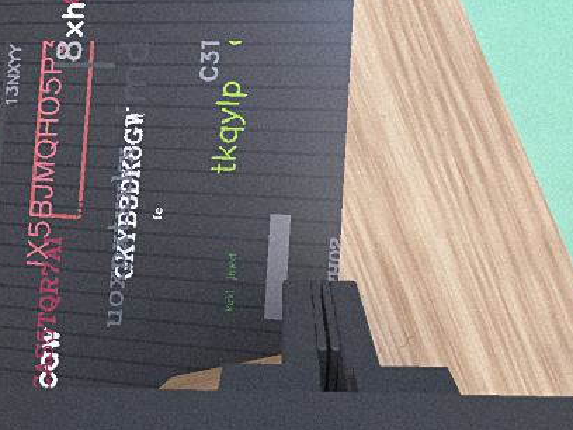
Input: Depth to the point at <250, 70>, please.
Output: The depth is 18.7 cm.
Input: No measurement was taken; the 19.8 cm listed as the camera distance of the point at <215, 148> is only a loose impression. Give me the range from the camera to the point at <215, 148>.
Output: Looks like 18.8 cm.
